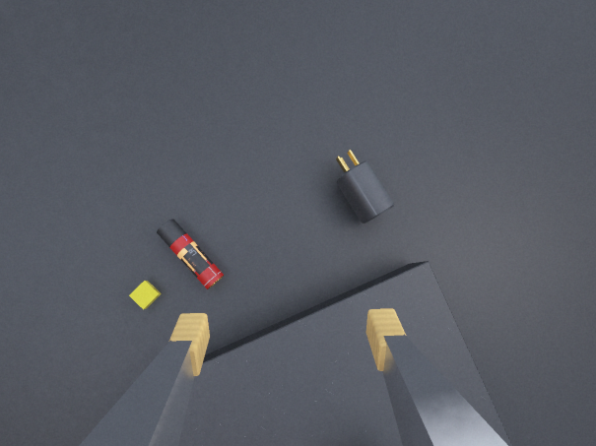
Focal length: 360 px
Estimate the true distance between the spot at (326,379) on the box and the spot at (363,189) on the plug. 15.7 centimetres
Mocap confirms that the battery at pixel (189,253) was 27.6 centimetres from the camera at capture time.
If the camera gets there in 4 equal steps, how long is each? Going by the figure you gave, it's 6.9 centimetres.
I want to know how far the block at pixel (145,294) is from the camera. 27.4 centimetres.
